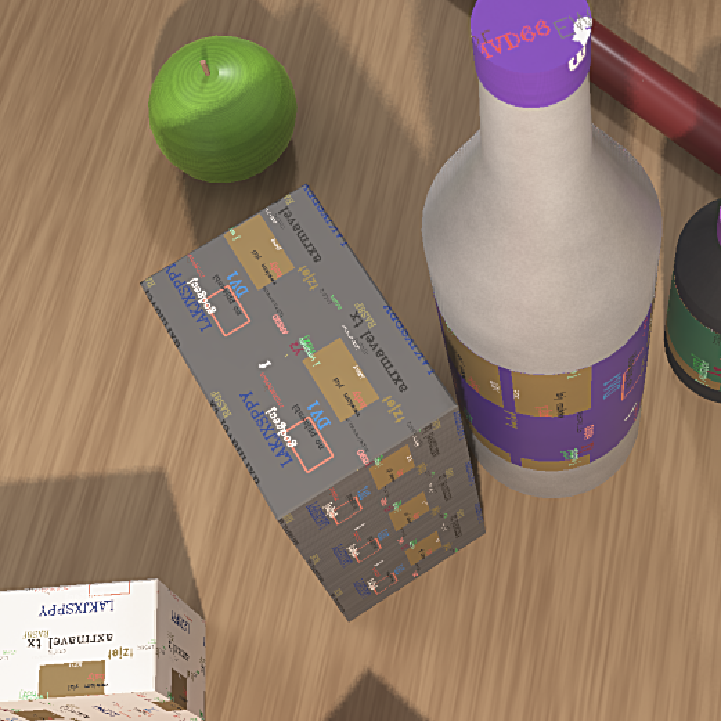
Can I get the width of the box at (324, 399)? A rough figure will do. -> 0.07 m
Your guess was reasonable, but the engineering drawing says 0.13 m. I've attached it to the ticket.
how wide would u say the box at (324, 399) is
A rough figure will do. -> 0.13 m
